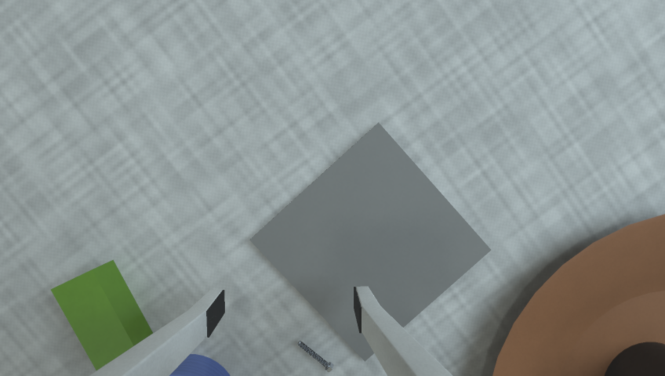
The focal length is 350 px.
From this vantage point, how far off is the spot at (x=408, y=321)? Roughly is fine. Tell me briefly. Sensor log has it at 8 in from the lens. Depth: 8 in.
